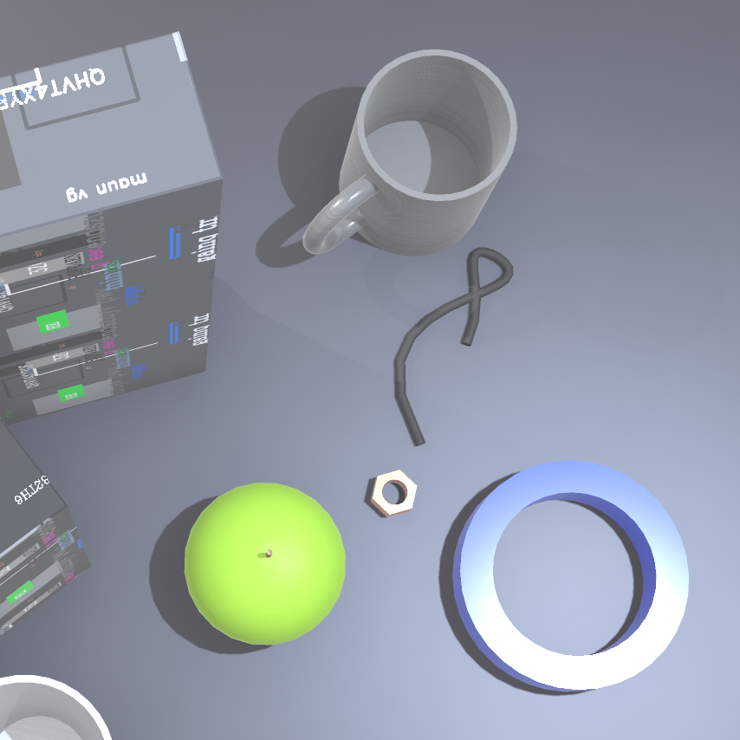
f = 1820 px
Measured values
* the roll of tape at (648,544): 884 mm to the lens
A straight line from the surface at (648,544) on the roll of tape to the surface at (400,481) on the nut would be 123 mm long.
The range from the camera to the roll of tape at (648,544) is 884 mm.
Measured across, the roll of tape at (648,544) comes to 111 mm.
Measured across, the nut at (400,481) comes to 23 mm.
